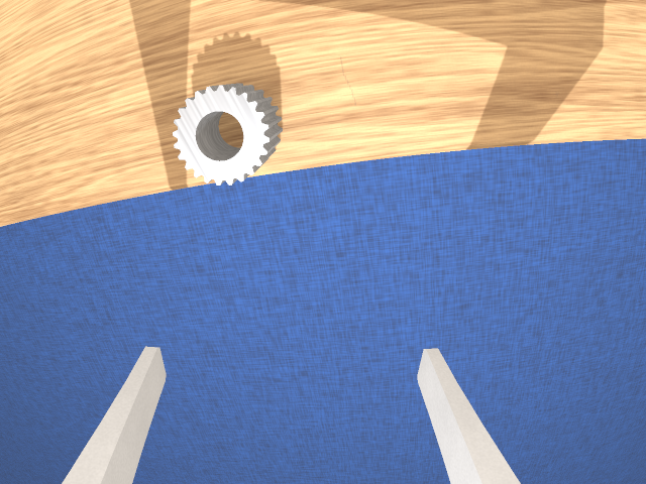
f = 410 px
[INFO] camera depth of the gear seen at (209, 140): 13 centimetres.
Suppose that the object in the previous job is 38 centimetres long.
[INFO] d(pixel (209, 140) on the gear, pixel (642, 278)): 134.6 centimetres.
